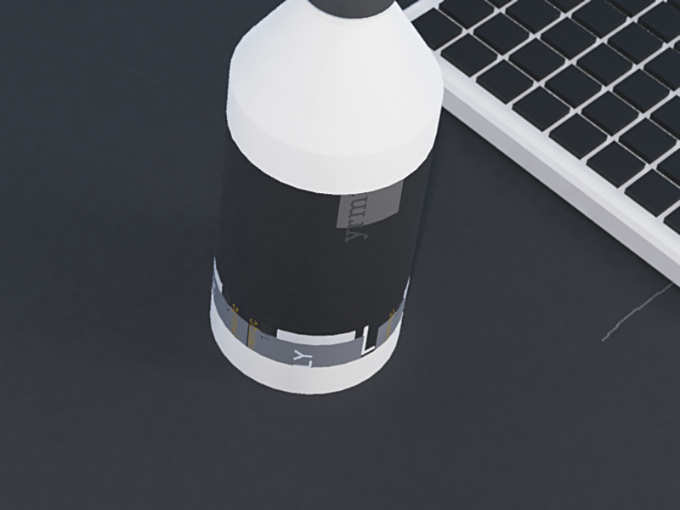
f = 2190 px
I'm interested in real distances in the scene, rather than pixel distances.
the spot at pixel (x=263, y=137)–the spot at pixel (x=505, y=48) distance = 0.209 m
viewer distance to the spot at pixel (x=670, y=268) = 0.806 m
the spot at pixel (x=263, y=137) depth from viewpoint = 0.677 m
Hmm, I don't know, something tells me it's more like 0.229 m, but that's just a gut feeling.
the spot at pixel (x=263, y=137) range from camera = 0.677 m
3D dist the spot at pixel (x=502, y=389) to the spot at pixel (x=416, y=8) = 0.181 m
